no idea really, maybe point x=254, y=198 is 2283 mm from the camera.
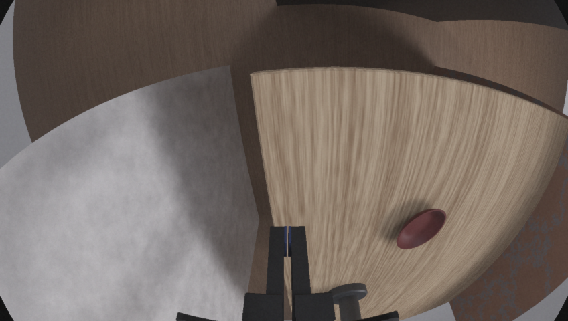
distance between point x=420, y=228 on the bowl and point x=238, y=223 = 918 mm
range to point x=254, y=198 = 1415 mm
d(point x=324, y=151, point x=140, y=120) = 396 mm
